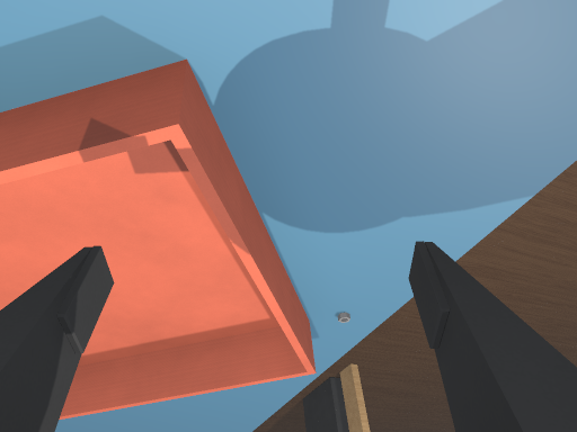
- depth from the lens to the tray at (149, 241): 0.295 metres
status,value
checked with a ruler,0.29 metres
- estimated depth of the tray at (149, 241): 0.29 metres
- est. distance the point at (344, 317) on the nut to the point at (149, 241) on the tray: 0.184 metres
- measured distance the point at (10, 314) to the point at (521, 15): 0.223 metres
